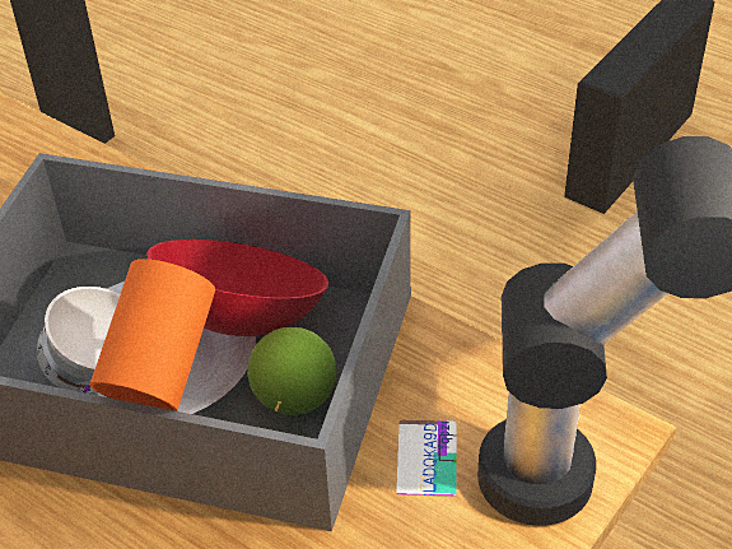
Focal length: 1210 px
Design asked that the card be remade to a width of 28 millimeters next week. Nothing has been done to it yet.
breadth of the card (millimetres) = 53
